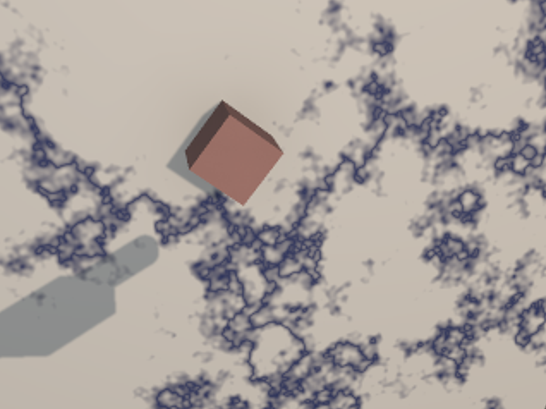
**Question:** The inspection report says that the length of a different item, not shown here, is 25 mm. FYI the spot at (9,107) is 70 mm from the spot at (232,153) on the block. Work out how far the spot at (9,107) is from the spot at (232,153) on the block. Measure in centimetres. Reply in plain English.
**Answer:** The 3D distance between the spot at (232,153) on the block and the spot at (9,107) comes to 7 cm.

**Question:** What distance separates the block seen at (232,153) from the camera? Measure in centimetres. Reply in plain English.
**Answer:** The block seen at (232,153) sits 22.7 cm from the camera.

